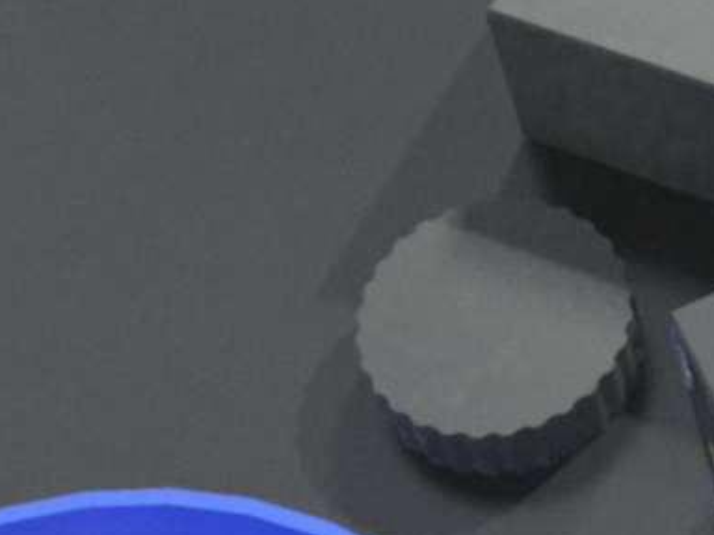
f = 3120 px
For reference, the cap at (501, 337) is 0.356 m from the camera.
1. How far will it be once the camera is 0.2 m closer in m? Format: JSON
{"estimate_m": 0.156}
